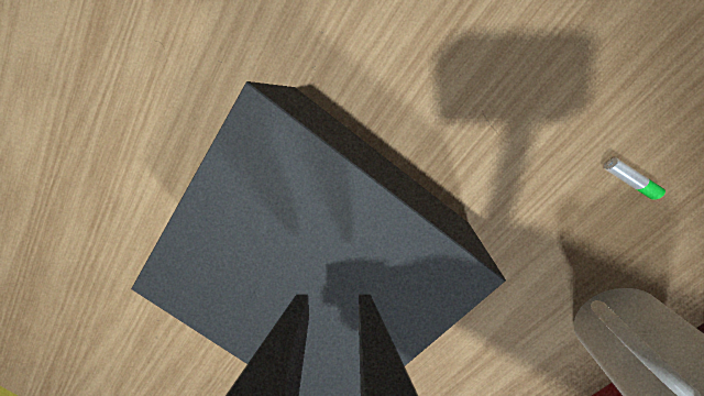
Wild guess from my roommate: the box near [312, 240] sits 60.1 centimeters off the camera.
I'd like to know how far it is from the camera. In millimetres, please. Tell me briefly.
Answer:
It's 175 mm away.
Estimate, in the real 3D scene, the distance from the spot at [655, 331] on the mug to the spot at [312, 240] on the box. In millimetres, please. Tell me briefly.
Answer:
Somewhere around 252 mm.
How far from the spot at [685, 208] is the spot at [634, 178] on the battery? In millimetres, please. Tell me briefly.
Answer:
The distance is about 57 mm.
